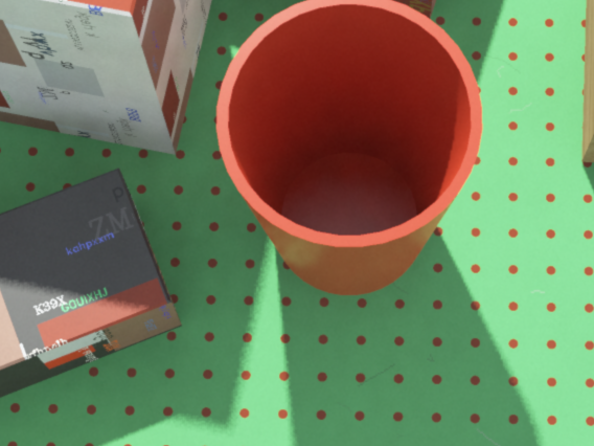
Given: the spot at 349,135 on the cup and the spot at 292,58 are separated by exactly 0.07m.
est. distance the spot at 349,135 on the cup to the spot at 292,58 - 0.07m
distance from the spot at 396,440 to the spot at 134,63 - 0.15m
